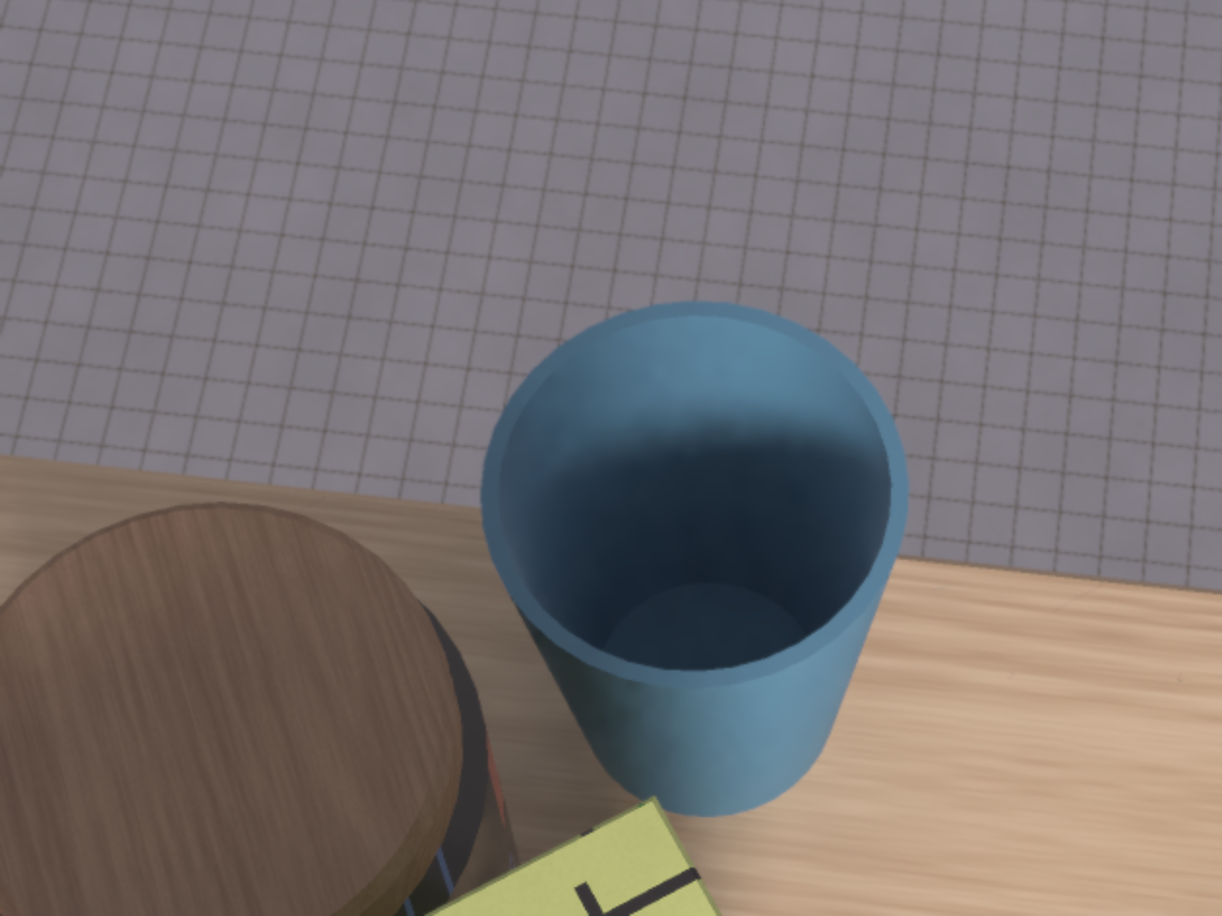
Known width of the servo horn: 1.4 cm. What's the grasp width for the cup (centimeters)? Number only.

7.1

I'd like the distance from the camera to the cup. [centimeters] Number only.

59.1

